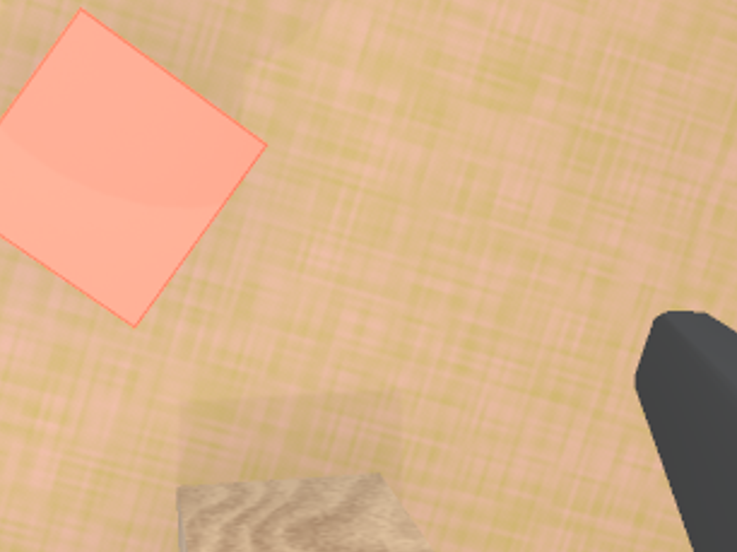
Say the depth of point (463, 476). 29.5 cm.
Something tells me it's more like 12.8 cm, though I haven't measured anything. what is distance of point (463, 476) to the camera 29.5 cm.
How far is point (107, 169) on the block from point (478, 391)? 13 cm.
